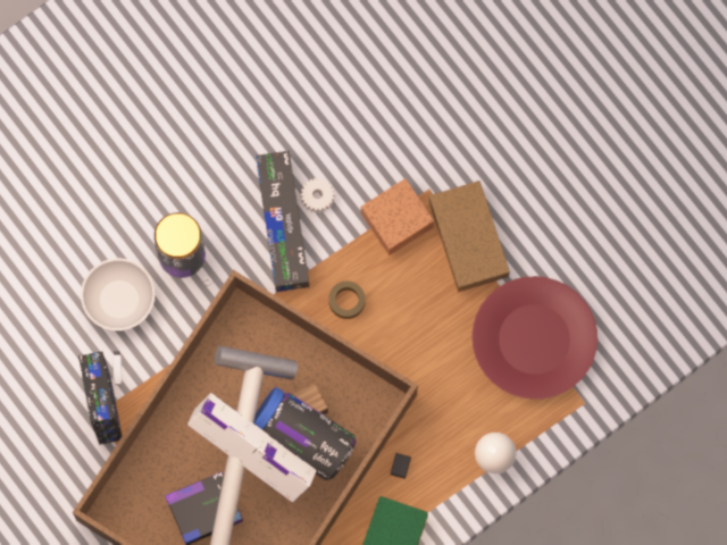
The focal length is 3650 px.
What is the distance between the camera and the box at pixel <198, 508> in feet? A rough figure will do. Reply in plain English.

I'd estimate 16 feet.

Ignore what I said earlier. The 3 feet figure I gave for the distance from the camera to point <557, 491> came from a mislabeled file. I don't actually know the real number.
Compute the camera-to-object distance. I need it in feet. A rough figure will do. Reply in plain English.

Close to 19 feet.

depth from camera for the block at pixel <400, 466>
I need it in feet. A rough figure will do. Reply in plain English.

I'd estimate 16 feet.

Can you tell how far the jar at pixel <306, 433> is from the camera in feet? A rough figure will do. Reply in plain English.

About 16 feet from the camera.

